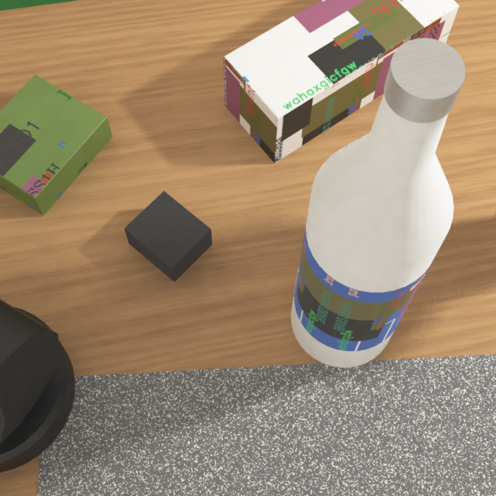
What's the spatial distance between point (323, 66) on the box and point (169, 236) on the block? About 17.3 cm
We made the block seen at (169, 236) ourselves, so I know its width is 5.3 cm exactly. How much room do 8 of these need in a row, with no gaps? 42.4 cm
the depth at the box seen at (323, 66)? About 60.6 cm
